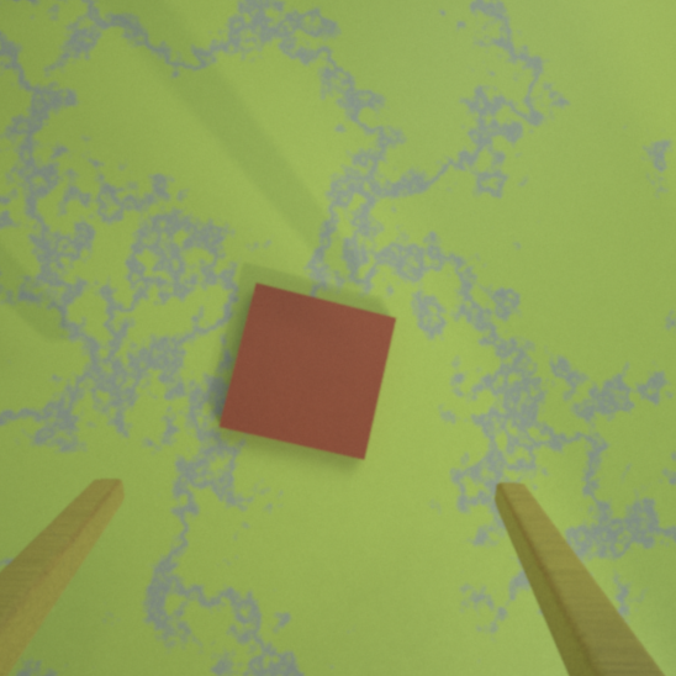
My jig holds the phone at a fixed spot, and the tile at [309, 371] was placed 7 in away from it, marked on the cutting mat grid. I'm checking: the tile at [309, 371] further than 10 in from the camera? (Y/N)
N.

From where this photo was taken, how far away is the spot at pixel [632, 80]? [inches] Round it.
About 8 in.

